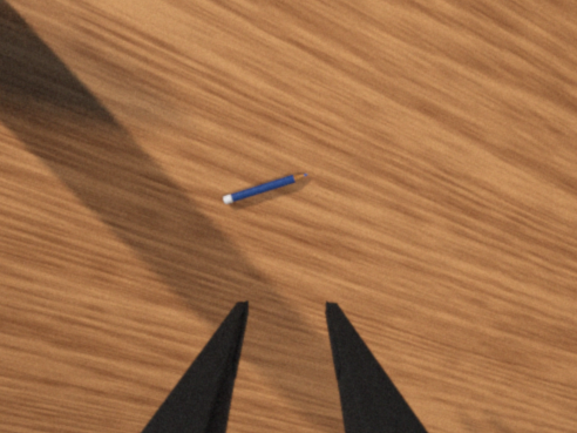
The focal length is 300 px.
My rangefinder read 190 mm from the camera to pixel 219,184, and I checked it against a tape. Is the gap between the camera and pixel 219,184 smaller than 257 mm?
Yes.
